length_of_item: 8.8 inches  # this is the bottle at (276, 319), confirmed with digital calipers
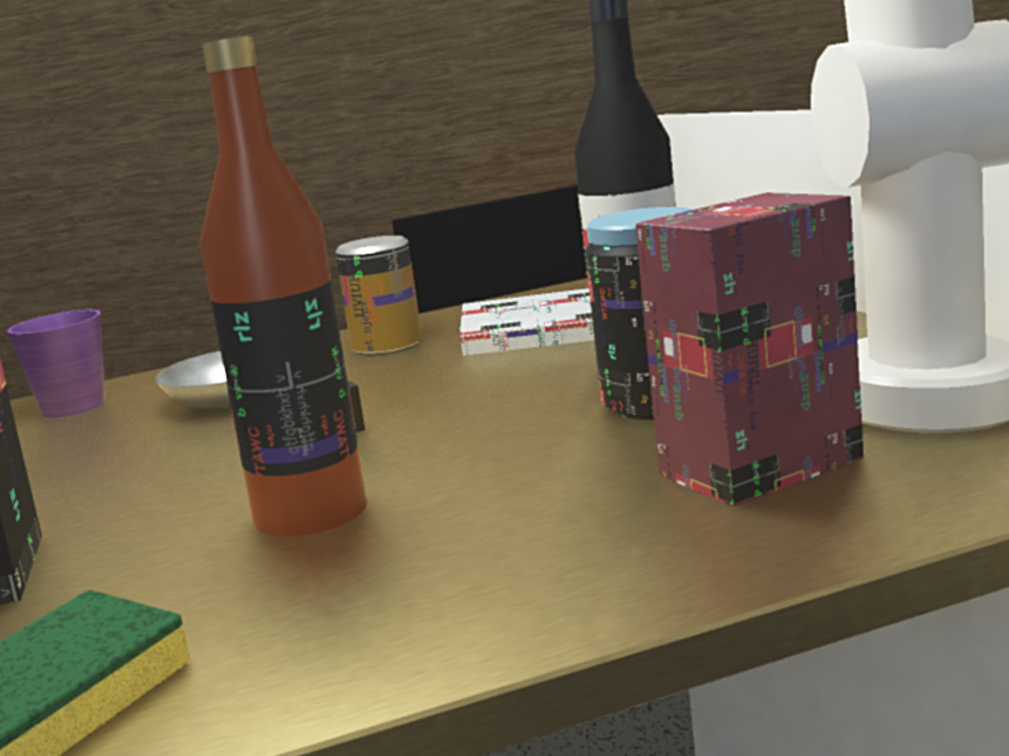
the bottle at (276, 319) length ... 8.8 inches
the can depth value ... 29.6 inches
